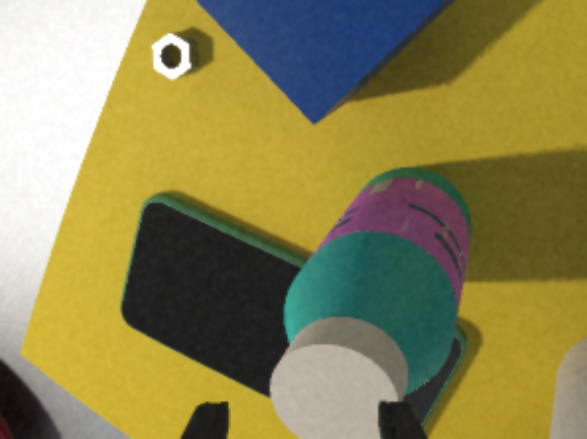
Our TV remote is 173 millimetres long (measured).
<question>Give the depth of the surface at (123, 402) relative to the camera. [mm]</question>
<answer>328</answer>
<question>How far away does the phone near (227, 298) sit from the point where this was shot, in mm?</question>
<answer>274</answer>
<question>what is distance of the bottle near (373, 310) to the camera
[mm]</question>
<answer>152</answer>
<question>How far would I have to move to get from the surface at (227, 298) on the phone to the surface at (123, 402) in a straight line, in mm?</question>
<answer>105</answer>
